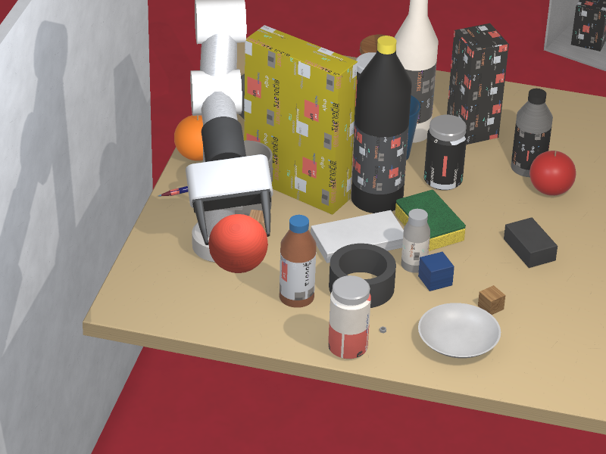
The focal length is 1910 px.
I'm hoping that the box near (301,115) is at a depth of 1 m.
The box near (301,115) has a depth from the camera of 3.1 m.
